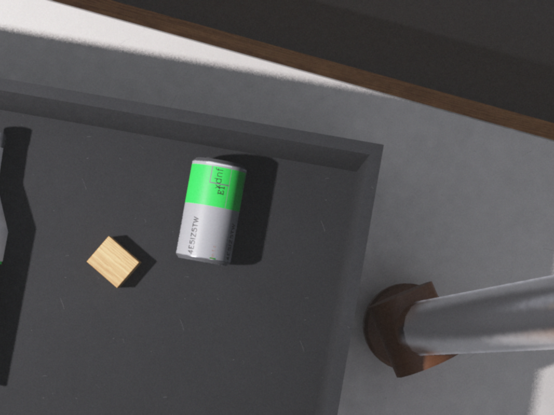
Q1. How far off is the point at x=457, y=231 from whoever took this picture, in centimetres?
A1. 155 centimetres.

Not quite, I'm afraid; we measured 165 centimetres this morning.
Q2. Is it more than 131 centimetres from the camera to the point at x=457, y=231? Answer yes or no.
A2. Yes.

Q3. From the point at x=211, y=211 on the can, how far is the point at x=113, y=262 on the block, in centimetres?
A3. 15 centimetres.

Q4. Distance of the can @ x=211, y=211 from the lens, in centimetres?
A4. 158 centimetres.

